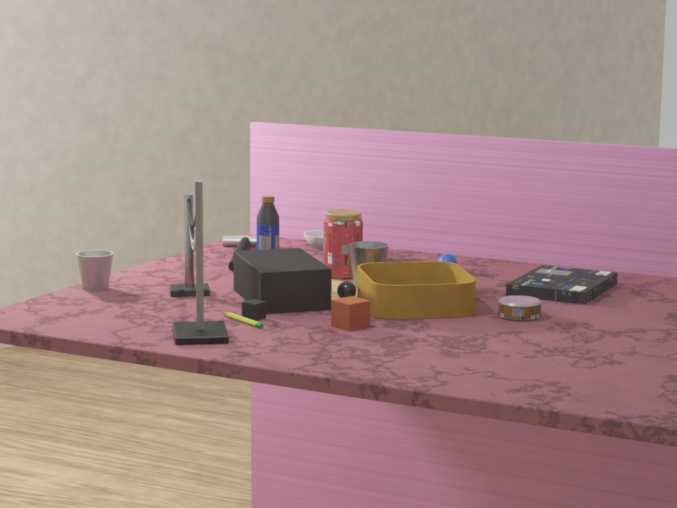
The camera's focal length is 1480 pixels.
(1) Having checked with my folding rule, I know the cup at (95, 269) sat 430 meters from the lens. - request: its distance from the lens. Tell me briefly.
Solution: Roughly 3.11 meters. The 430 meters figure must have the wrong number or unit.
